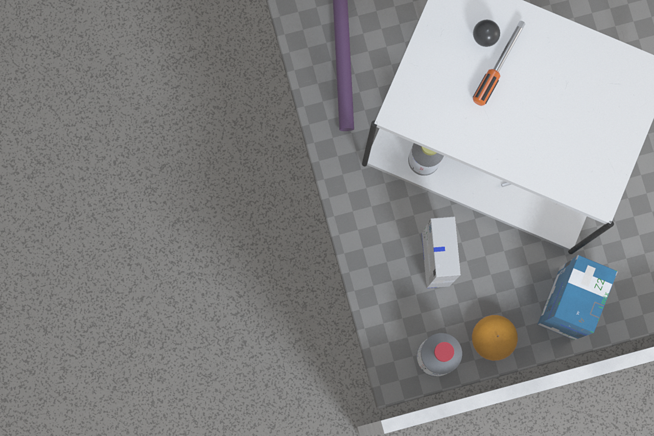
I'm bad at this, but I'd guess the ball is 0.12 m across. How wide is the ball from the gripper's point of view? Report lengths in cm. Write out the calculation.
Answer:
Depth ≈ 216.7 cm
Endpoints: (477, 42), (496, 23)
Apparent size = √((496 - 477)² + (42 - 23)²) = 27 px
Focal length ≈ 1500 px
True size = depth · apparent size / focal length = 216.7 · 27 / 1500 = 3.9 cm
